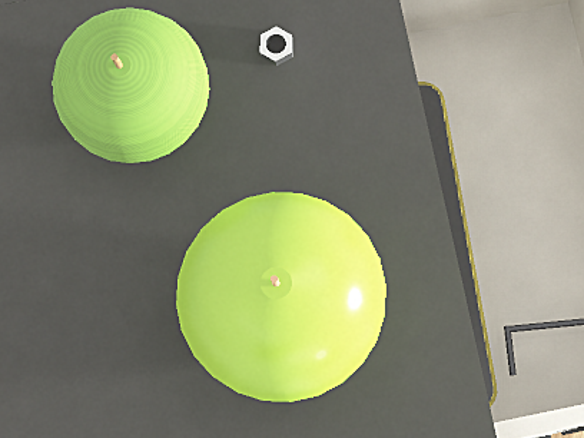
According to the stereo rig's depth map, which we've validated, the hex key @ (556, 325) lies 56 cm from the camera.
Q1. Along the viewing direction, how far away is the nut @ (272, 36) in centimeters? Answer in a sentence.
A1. Along the camera's viewing axis, the nut @ (272, 36) is 50 cm out.

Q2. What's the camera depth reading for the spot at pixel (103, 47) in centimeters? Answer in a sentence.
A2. The distance between the lens and the spot at pixel (103, 47) is 46 cm.

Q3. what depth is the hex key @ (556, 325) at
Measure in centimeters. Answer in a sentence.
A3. The depth of the hex key @ (556, 325) is 56 cm.

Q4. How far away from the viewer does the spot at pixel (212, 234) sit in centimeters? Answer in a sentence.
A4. Measured from the camera, the spot at pixel (212, 234) is 44 cm away.

